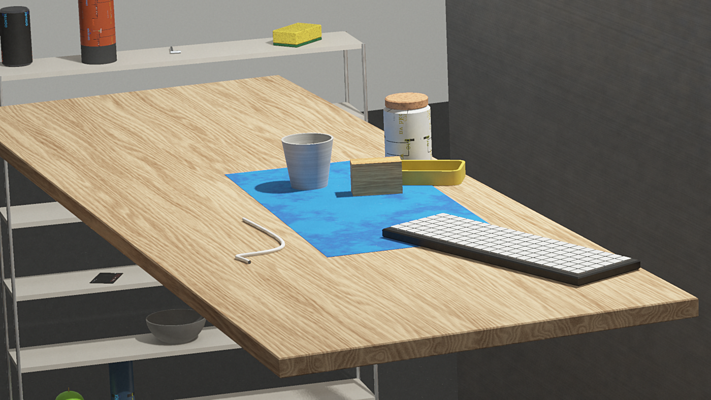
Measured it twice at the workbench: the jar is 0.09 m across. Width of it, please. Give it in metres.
0.09 m
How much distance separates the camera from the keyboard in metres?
5.49 m
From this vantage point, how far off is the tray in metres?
6.04 m
